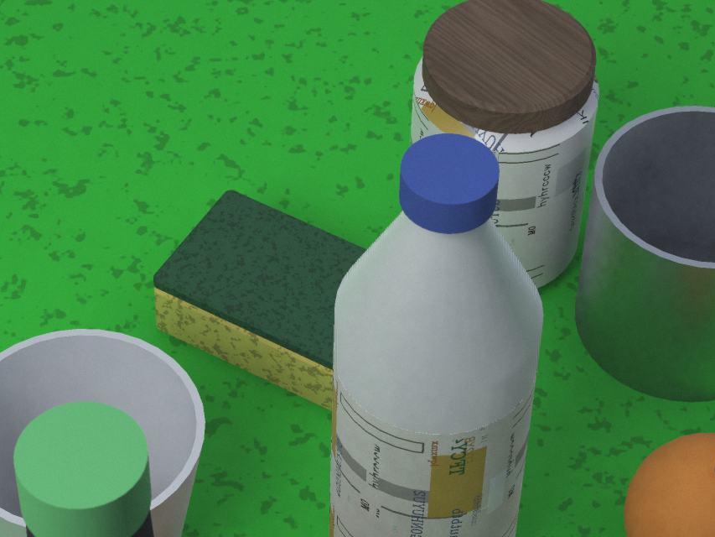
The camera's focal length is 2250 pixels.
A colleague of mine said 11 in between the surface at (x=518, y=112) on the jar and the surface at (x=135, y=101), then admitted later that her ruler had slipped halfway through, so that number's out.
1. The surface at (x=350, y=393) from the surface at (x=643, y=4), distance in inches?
approximately 15.4 in
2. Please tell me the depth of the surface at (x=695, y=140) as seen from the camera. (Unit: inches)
approximately 35.8 in
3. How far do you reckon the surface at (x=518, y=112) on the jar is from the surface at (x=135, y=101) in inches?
approximately 8.8 in
